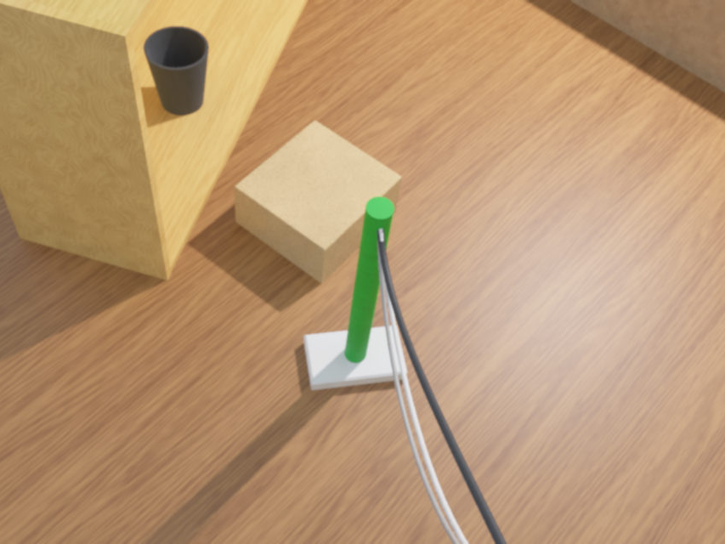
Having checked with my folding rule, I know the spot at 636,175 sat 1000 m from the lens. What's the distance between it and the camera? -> About 1001 mm, going by the photo. Is 1000 m a typo?
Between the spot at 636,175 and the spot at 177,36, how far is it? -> approx. 542 mm
